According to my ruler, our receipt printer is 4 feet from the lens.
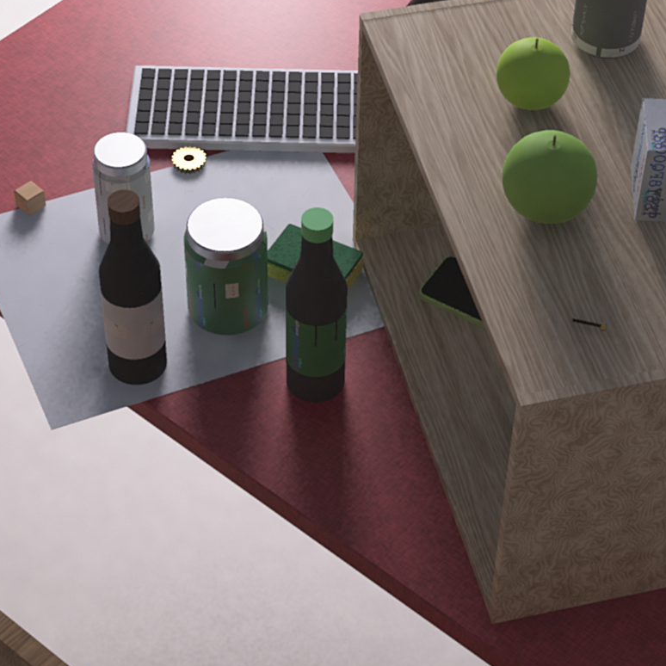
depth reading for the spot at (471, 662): 9 feet
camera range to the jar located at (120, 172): 7 feet
